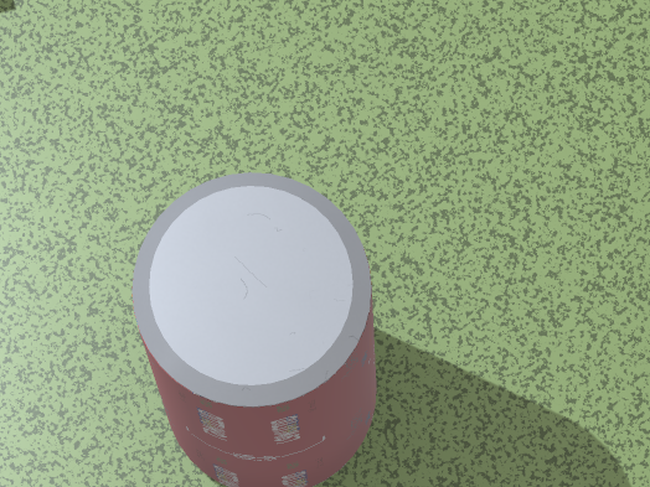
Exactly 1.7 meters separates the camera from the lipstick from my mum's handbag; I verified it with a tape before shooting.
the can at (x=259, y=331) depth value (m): 0.915
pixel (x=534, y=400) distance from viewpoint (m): 1.046
